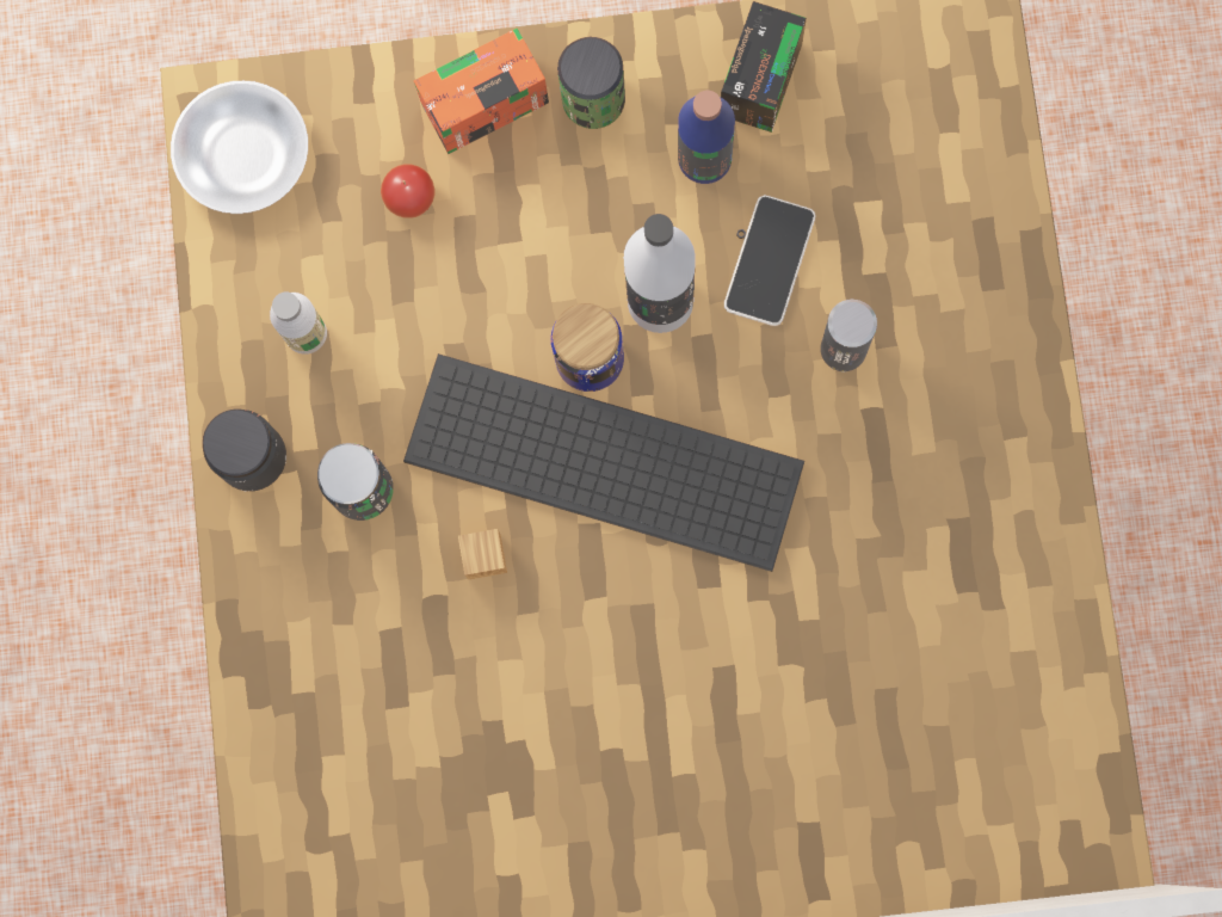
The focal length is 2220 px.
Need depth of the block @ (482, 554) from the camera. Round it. 8 feet
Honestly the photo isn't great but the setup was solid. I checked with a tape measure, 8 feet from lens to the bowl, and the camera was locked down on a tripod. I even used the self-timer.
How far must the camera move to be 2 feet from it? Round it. 6 feet
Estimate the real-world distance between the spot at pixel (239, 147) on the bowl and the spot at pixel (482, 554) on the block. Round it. 2 feet
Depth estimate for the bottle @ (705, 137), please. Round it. 7 feet
